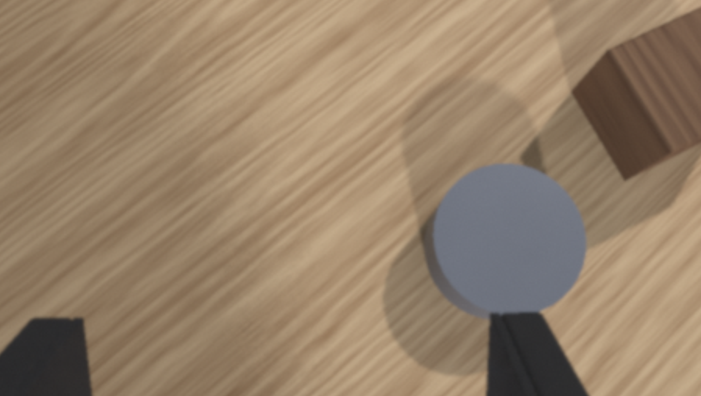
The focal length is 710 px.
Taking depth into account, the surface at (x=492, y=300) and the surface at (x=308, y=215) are 9 centimetres apart.
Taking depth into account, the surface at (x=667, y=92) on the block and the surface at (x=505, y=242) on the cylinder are 9 centimetres apart.
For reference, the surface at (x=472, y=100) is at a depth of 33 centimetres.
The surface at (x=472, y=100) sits 33 centimetres from the camera.
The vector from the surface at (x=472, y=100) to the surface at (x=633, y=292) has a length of 11 centimetres.
